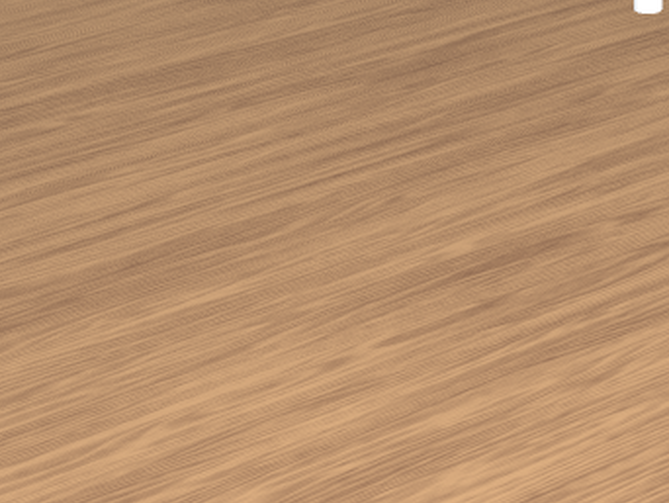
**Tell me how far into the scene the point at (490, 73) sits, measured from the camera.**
Roughly 156.2 centimeters

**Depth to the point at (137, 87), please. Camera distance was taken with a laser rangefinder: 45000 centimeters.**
Roughly 156.6 centimeters. The 45000 centimeters figure must have the wrong number or unit.

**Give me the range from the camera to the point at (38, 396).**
Roughly 110.7 centimeters

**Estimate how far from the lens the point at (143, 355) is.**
Roughly 114.8 centimeters

